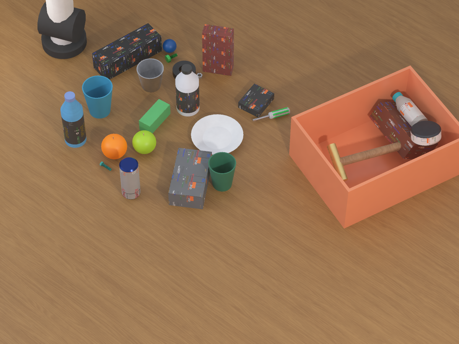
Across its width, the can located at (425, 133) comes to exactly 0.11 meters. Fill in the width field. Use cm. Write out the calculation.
Real size ≈ 11.0 cm (from the question)
Answer: 11.0 cm
